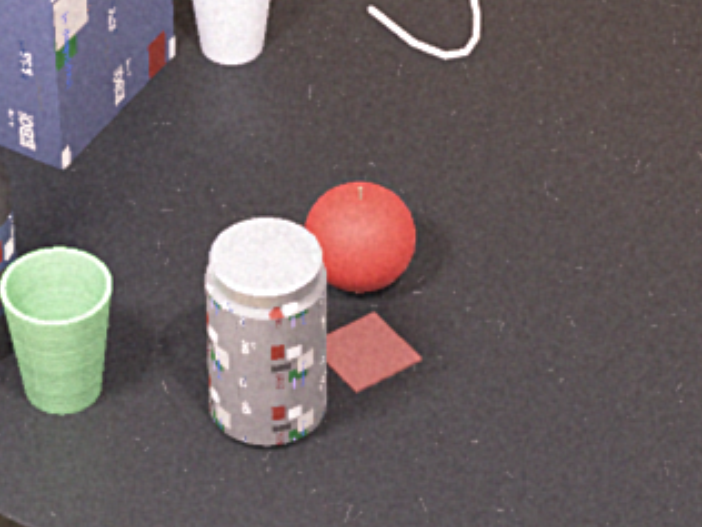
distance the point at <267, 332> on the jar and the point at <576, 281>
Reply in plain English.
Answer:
A string stretched from the point at <267, 332> on the jar to the point at <576, 281> would measure 0.9 ft.
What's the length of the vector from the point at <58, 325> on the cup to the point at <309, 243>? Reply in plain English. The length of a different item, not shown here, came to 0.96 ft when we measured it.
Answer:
A string stretched from the point at <58, 325> on the cup to the point at <309, 243> would measure 0.6 ft.
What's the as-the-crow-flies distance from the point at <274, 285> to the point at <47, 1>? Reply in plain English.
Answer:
As the crow flies, the point at <274, 285> to the point at <47, 1> is 1 ft.
